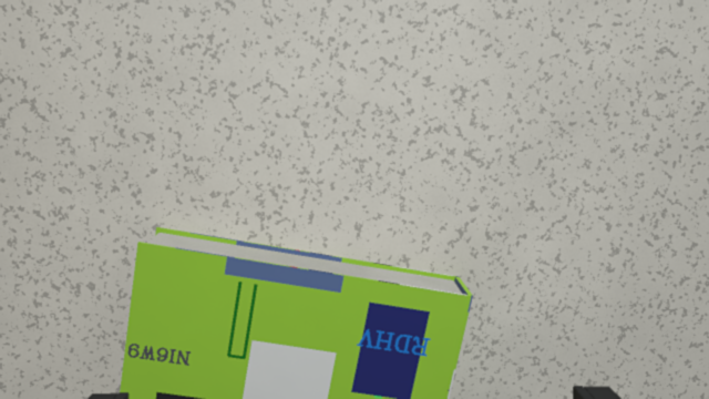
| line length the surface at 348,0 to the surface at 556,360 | 18.8 cm |
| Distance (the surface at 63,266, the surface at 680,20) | 28.4 cm |
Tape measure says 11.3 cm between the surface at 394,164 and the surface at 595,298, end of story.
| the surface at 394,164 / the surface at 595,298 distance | 11.3 cm |
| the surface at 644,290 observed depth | 25.7 cm |
